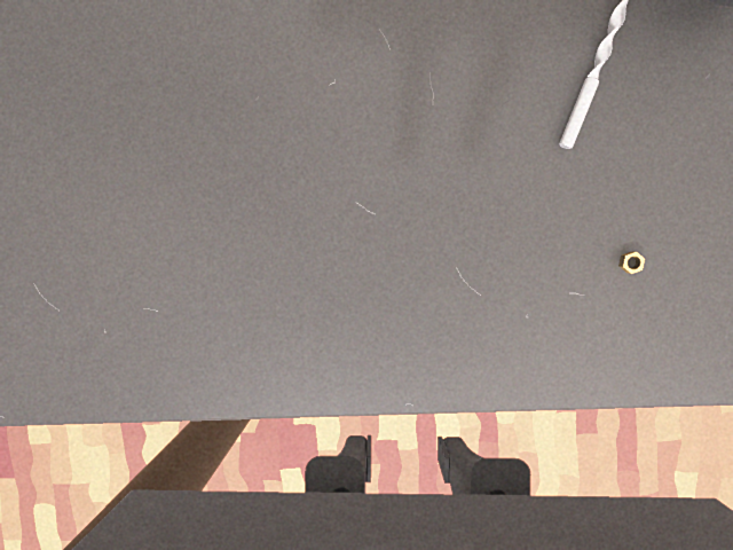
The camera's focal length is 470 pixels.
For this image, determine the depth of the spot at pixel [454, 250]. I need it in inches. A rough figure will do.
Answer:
Around 10 in.
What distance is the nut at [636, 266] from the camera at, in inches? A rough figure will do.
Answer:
Around 9 in.
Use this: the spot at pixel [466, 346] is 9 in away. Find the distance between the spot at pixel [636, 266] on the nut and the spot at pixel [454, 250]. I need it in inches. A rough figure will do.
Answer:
Around 3 in.
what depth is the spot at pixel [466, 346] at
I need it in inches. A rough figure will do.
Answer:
9 in.
